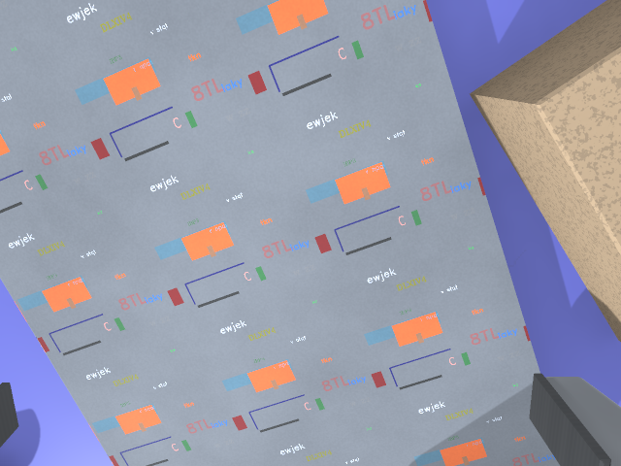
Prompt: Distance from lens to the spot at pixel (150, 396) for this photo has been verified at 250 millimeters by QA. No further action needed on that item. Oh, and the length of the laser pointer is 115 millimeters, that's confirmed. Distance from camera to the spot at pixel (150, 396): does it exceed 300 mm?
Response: No.

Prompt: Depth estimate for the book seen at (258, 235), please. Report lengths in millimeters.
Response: 223 mm.

